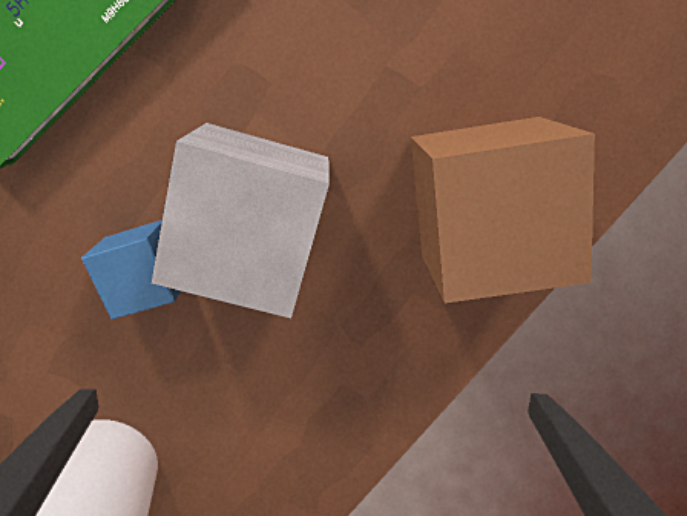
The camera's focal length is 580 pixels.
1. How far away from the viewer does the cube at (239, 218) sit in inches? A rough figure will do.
The depth is 9 inches.
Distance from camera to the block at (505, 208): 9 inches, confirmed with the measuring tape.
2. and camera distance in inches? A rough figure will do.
Using the given value, 9 inches.
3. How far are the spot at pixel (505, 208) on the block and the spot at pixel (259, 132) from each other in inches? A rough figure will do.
Straight line: 5 inches.
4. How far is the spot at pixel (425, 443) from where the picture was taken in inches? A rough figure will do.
Depth: 13 inches.
